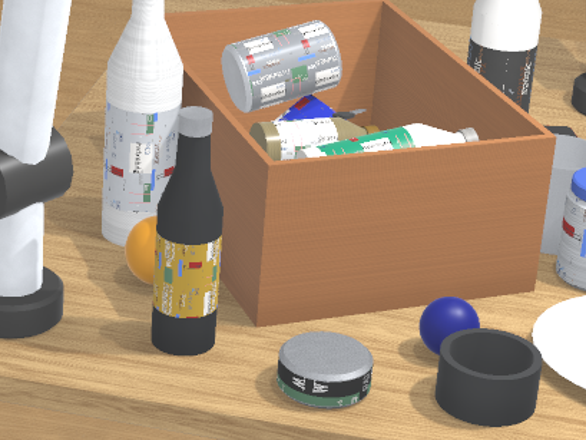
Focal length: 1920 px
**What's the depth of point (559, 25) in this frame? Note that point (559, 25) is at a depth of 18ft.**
18ft.

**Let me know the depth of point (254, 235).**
6.1ft.

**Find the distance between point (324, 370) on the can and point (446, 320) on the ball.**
0.5ft.

